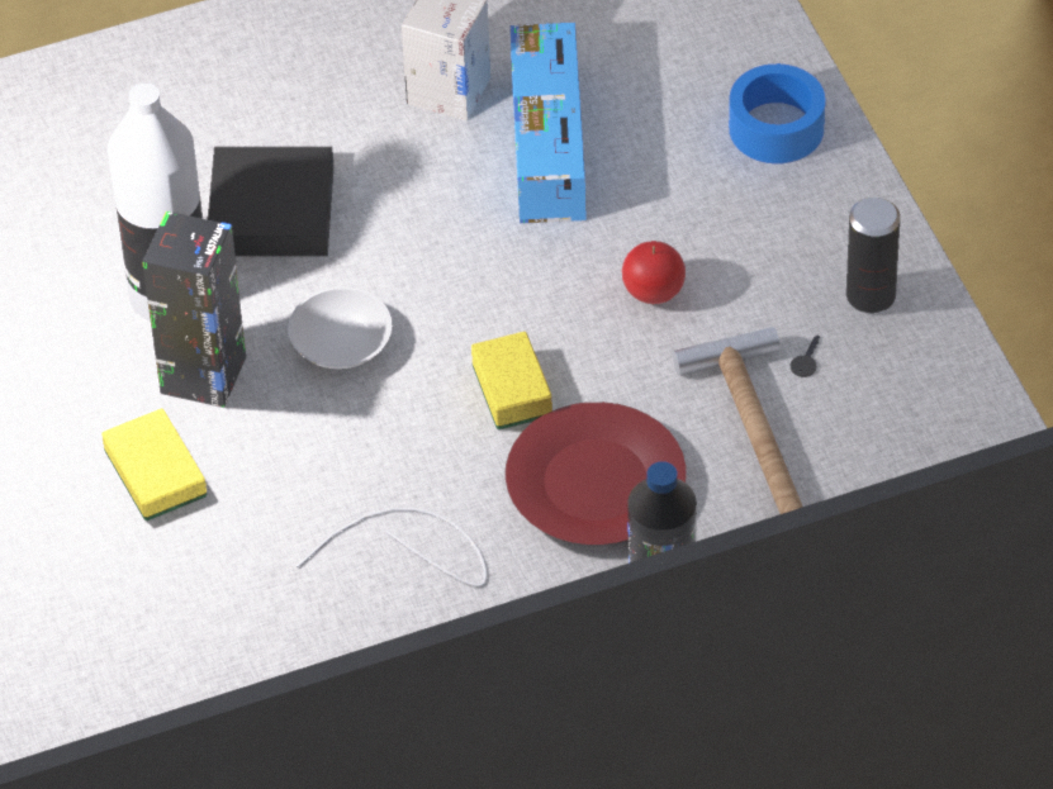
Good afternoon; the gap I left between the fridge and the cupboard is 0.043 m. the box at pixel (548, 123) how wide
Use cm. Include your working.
Distance ≈ 495.0 cm
Edges: (514, 124), (581, 121)
Size in the image = √((581 − 514)² + (124 − 121)²) = 67 px
Focal length ≈ 4600 px
True size = distance × size in the image ÷ focal length = 495.0 × 67 ÷ 4600 = 7.2 cm
